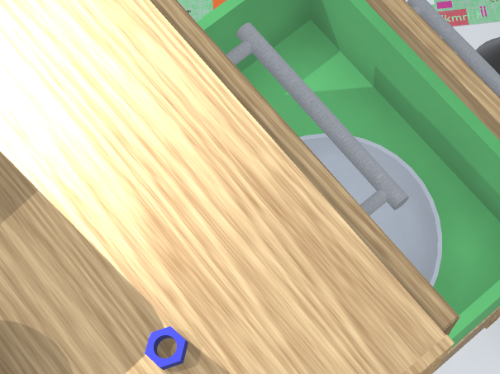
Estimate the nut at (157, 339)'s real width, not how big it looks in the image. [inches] 0.8 in wide.
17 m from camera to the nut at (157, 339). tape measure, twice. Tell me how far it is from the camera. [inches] It looks closer to 17.1 in, so I'd double-check that 17 m.
